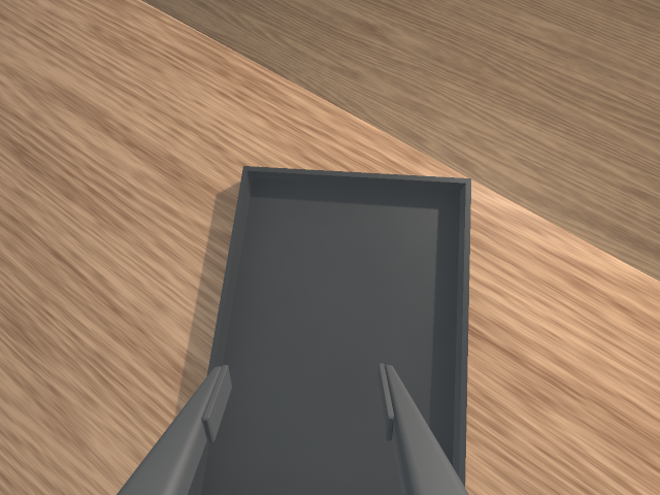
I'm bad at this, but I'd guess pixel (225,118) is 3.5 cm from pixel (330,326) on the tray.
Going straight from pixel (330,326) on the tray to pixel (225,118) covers 22.6 cm.
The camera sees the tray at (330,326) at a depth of 27.8 cm.
